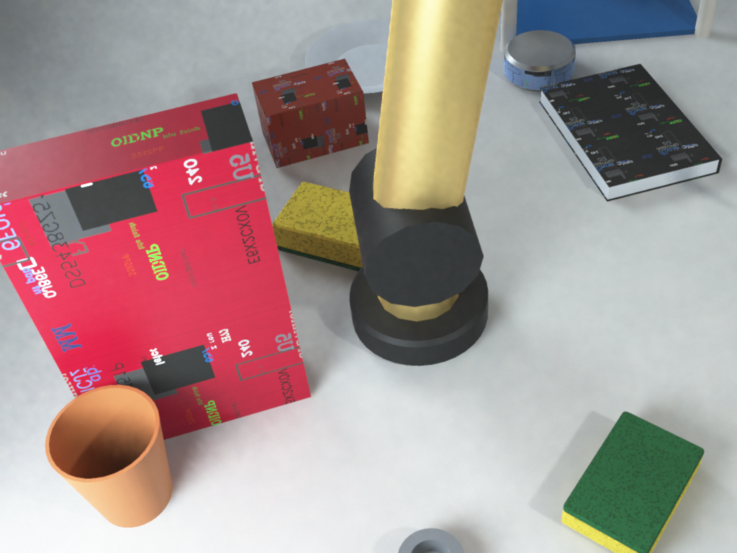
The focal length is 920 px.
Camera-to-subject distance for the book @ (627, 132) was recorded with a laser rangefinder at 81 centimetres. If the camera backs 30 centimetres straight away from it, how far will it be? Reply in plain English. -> It works out to 111 centimetres.
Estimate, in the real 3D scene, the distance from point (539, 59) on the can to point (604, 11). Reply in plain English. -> Straight line: 14.1 centimetres.
